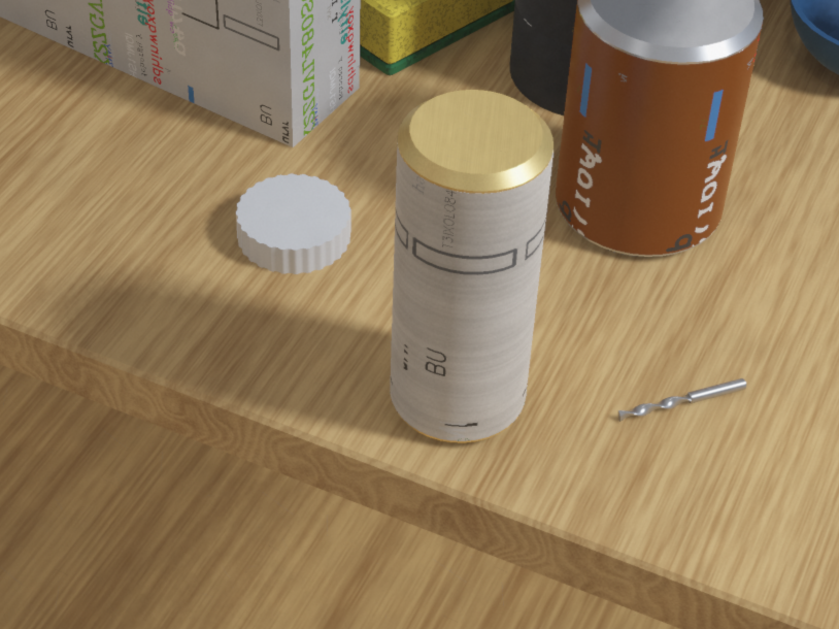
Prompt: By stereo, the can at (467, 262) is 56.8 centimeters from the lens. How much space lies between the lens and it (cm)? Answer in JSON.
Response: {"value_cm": 56.8}

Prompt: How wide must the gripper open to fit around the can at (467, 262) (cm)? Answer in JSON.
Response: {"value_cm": 4.9}

